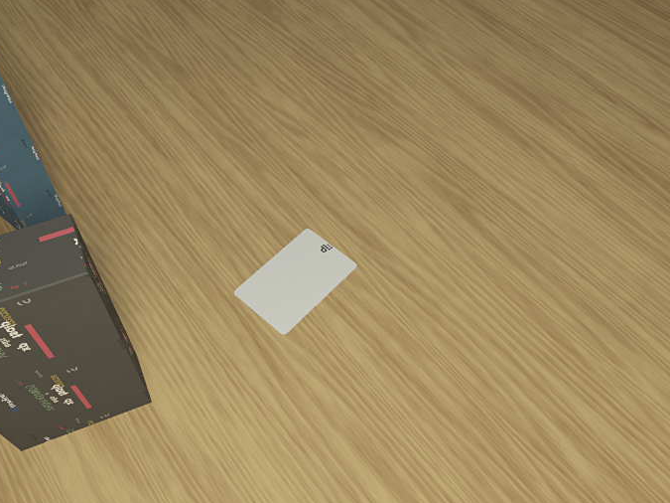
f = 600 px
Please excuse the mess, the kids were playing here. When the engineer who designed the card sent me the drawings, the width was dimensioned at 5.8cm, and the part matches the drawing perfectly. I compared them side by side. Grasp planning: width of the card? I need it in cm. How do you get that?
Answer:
Real size ≈ 5.8 cm (from the question)
Answer: 5.8 cm
